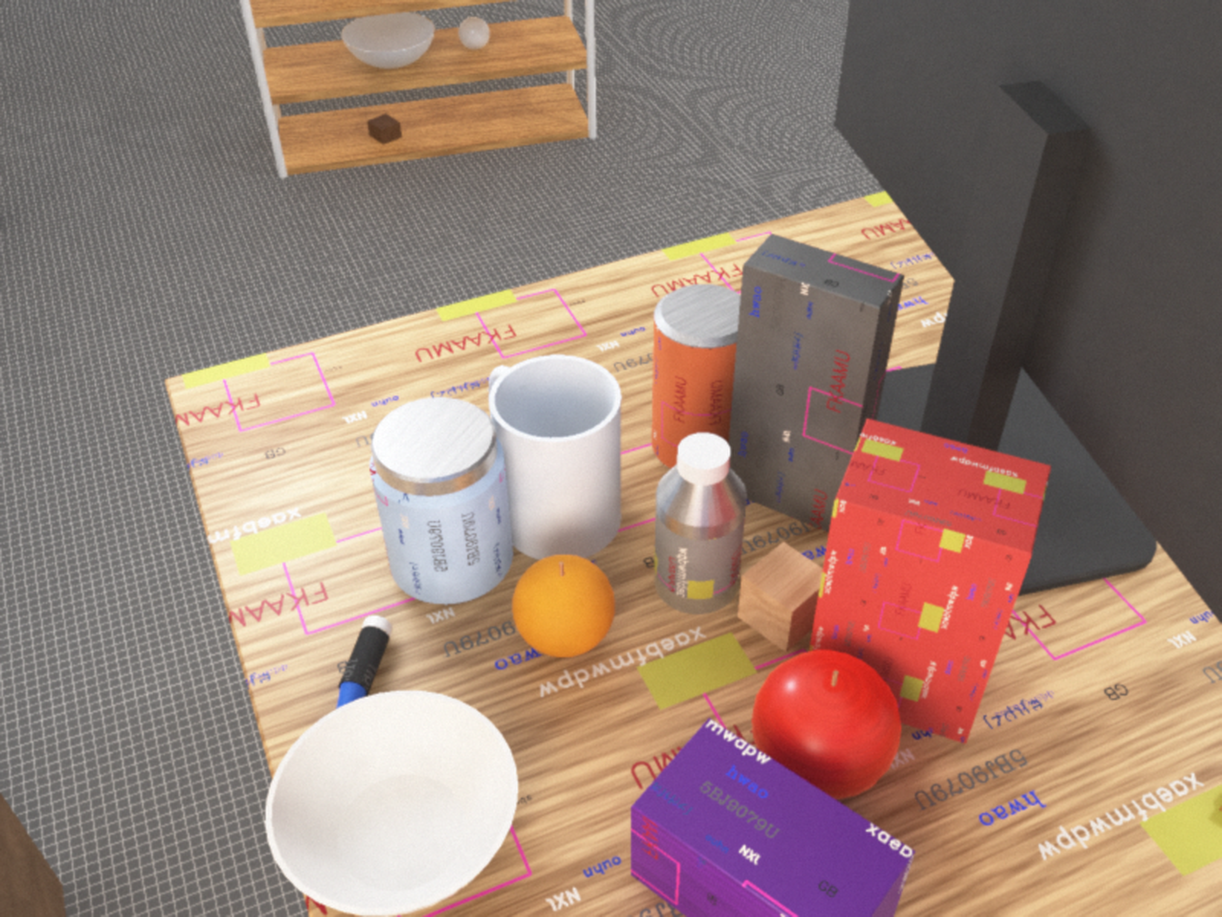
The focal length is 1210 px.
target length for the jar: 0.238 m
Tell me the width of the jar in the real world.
0.076 m.

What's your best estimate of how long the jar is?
0.128 m.

